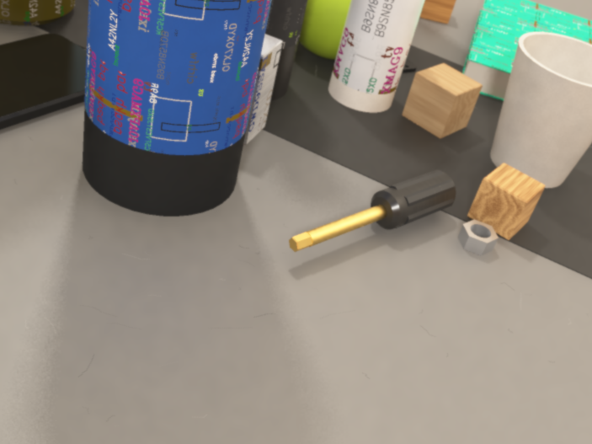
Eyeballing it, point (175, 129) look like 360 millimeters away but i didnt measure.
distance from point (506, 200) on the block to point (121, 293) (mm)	232
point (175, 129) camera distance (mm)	381
